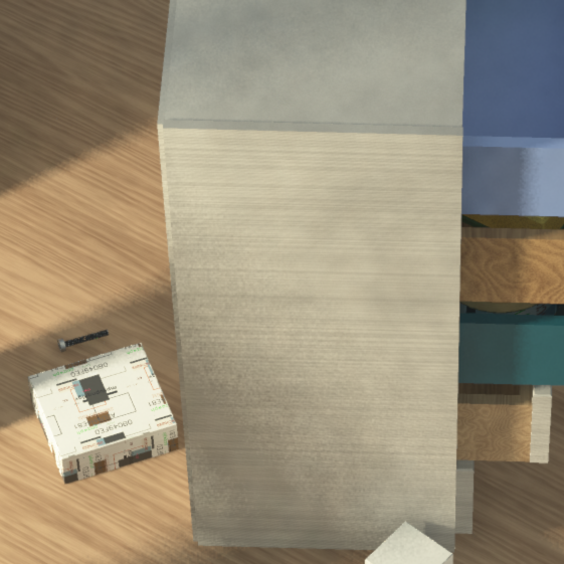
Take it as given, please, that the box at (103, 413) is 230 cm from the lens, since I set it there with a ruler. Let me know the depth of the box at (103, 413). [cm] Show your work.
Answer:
Distance ≈ 230.0 cm (given)
So the depth is 230.0 cm.
